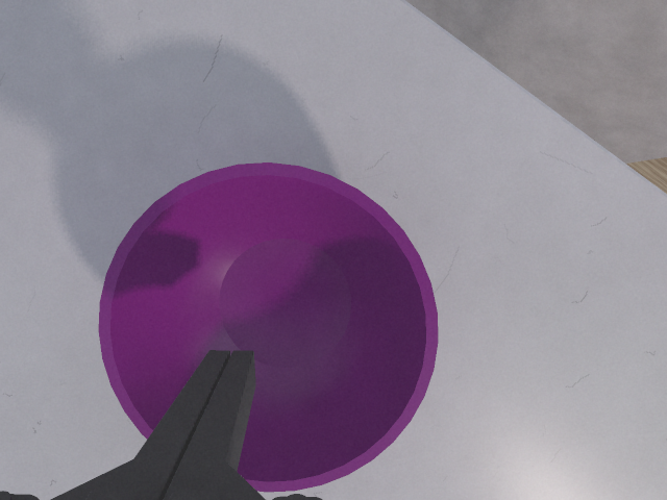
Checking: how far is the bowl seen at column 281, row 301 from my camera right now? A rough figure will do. 12cm
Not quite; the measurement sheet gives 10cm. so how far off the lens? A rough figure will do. 10cm
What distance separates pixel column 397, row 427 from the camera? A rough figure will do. 8cm
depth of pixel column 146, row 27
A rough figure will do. 10cm
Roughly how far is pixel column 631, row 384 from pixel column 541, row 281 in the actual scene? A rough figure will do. 4cm
